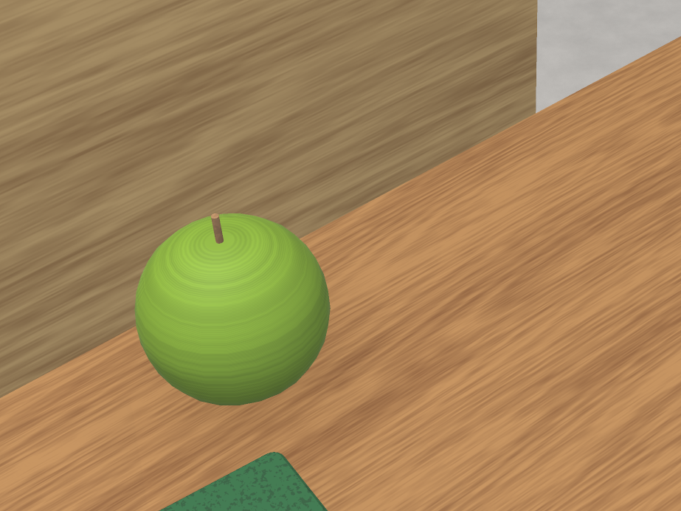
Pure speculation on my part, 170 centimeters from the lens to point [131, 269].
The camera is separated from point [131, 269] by 85.2 centimeters.
